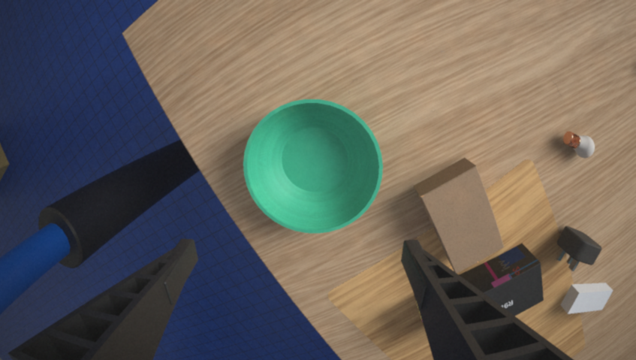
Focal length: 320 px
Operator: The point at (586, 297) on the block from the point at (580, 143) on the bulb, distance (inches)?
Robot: 8.7
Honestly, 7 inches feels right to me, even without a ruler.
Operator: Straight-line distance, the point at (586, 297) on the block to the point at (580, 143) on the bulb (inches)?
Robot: 8.7
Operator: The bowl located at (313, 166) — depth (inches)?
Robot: 10.7
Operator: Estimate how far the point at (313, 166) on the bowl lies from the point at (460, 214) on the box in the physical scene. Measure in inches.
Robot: 5.3
